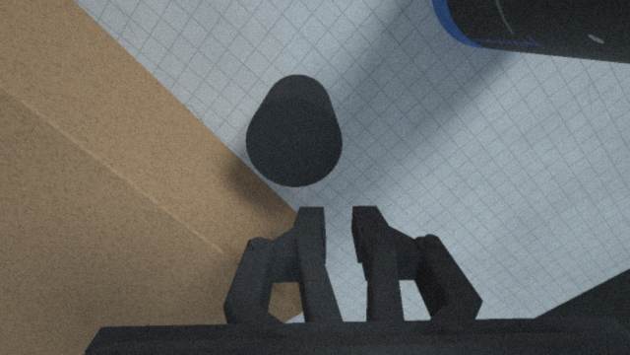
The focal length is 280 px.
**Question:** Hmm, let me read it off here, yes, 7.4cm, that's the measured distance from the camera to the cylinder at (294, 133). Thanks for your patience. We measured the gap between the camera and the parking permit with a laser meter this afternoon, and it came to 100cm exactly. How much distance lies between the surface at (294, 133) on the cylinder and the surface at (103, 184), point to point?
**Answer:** I get 4.7cm.

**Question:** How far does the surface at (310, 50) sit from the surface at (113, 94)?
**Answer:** It comes to 6.3cm.

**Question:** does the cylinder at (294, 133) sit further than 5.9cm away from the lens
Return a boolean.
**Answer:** True

